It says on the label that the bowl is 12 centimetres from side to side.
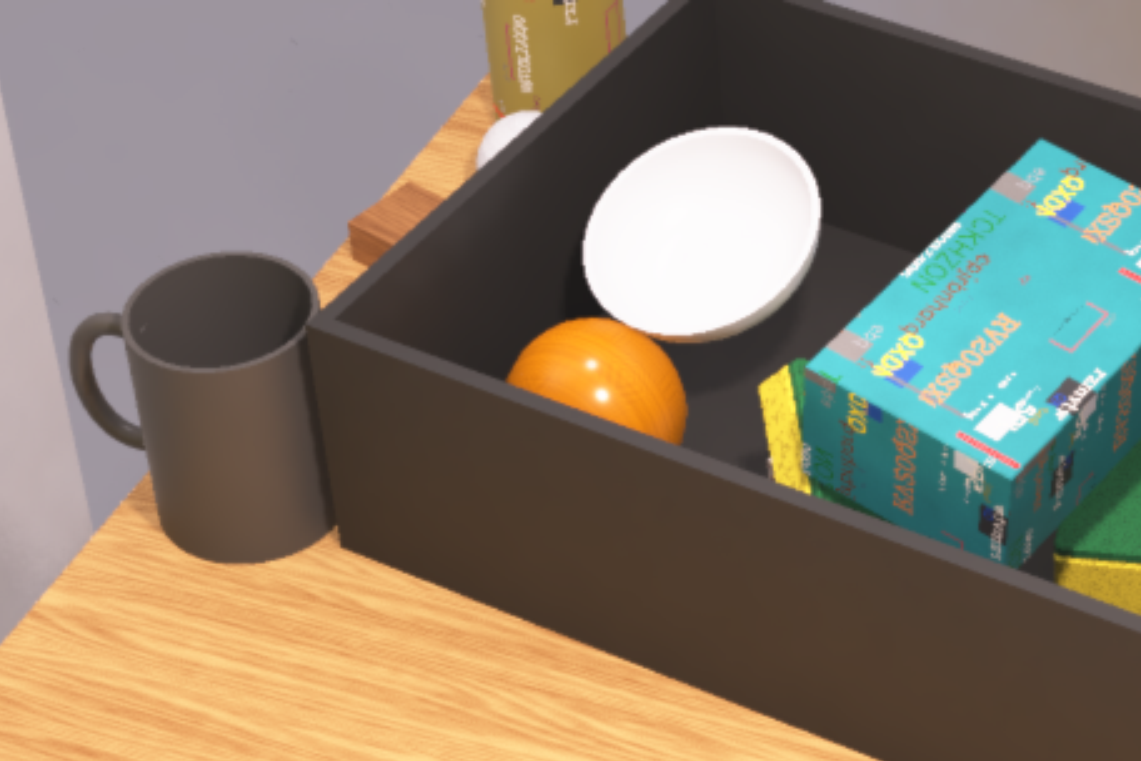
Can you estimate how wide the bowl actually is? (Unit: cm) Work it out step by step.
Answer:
Actual size ≈ 12.0 cm (given)
There's nothing to calculate: the width is 12.0 cm.
